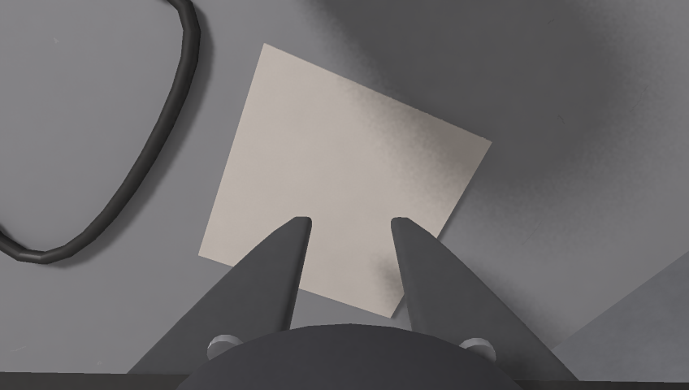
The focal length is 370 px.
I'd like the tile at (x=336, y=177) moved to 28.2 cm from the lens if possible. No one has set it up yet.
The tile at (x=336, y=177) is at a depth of 16.7 cm.
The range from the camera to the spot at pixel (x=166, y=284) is 19.2 cm.
